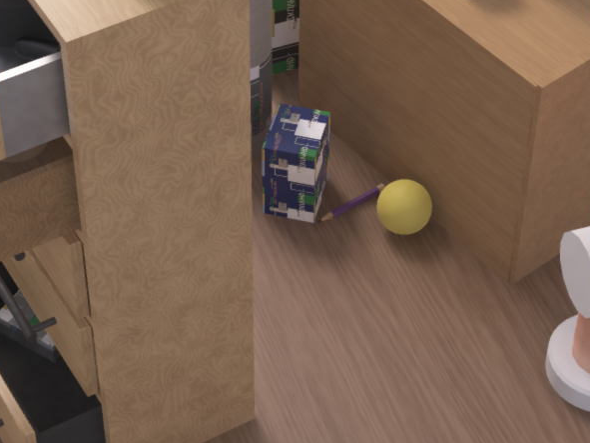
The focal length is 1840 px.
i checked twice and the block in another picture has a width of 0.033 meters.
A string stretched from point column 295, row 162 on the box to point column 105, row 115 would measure 0.6 meters.
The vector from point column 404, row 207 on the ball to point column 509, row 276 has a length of 0.15 meters.
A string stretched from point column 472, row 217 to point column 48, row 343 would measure 0.52 meters.
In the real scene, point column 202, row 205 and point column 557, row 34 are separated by 0.49 meters, point to point.
